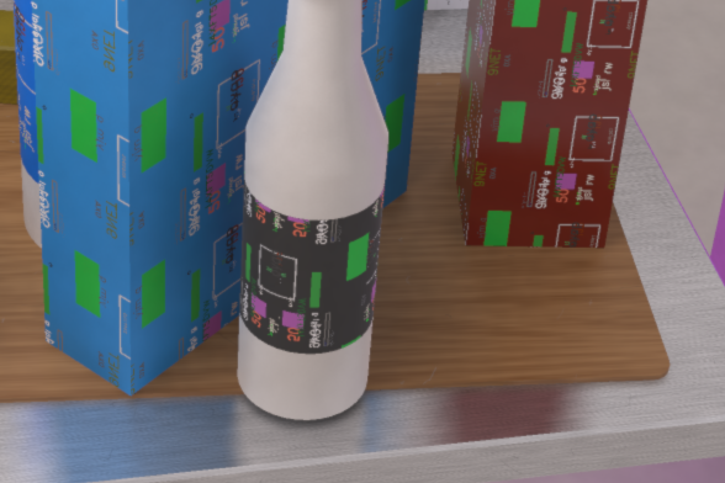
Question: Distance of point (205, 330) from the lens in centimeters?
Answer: ~93.1 centimetres

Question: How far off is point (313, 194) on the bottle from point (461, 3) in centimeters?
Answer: ~38.5 centimetres

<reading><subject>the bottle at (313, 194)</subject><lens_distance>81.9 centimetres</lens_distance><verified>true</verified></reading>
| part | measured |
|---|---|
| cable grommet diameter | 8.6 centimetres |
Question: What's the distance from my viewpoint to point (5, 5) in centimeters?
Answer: ~115.2 centimetres

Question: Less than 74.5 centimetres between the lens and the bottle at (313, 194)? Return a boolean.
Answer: false

